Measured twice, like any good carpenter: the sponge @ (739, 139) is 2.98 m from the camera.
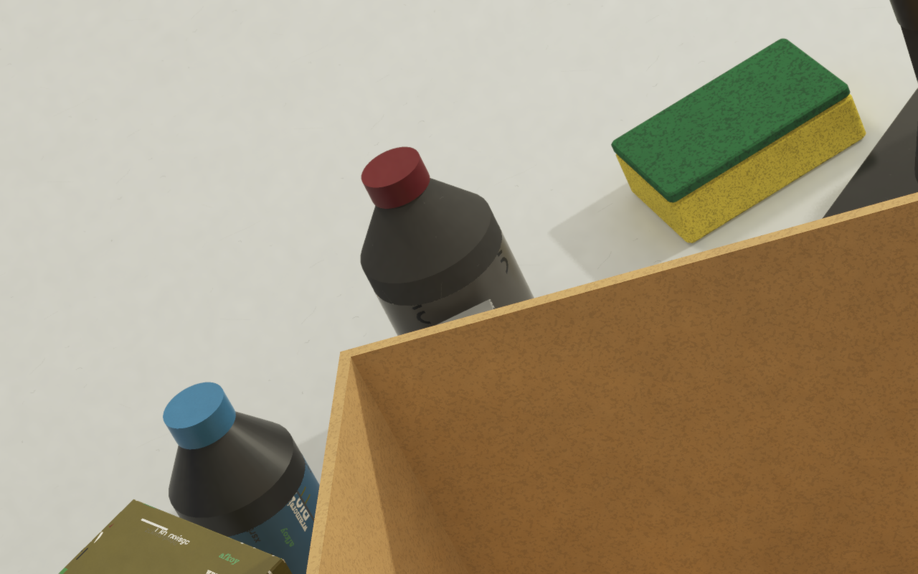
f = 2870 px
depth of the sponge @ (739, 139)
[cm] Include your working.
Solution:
Distance from the camera ≈ 298.0 cm (given)
There's nothing to calculate: the depth is 298.0 cm.
